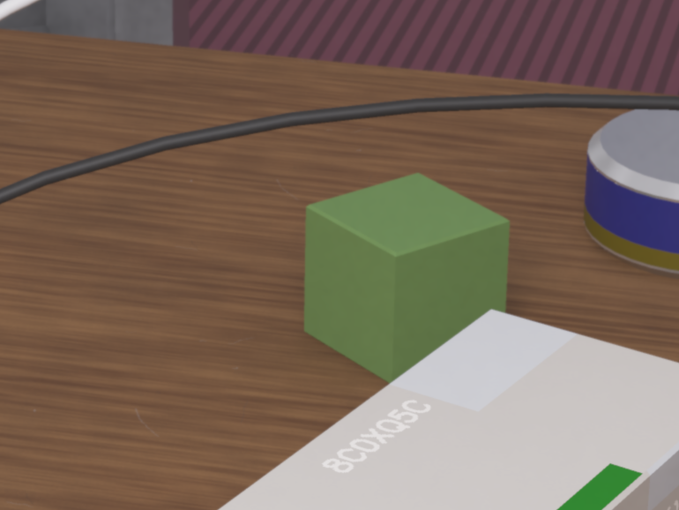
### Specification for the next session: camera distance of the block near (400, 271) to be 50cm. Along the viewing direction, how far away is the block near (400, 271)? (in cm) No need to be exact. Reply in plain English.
The depth of the block near (400, 271) is 92cm.

